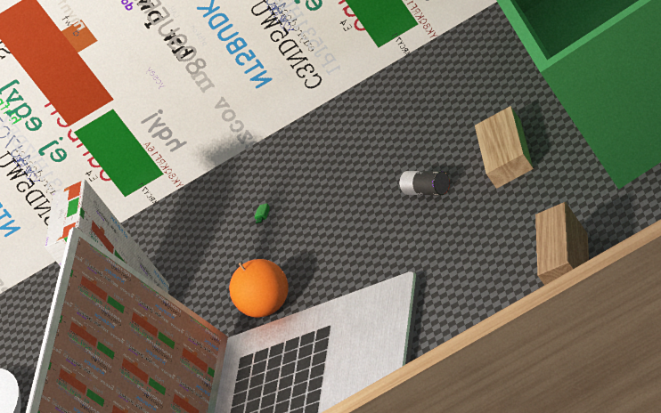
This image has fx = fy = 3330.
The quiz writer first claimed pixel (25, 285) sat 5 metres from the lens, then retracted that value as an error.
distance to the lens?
3.88 metres
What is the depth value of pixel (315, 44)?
3.82 metres
